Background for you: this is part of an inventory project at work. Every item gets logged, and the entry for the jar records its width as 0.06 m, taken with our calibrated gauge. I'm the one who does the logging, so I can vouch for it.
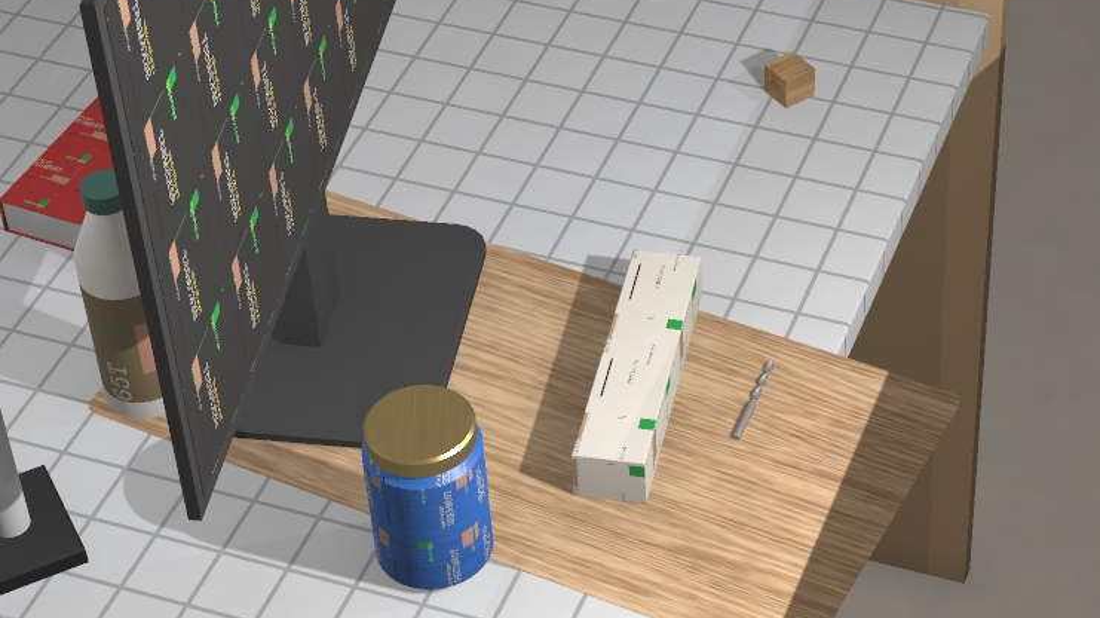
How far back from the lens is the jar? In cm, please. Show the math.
Physical size ≈ 6.0 cm (as stated)
Opposite edges: (367, 495), (486, 478)
Size in the image = √((486 − 367)² + (495 − 478)²) = 120 px
Focal length ≈ 2690 px
Distance = focal length × physical size ÷ size in the image = 2690 × 6.0 ÷ 120 = 134.5 cm
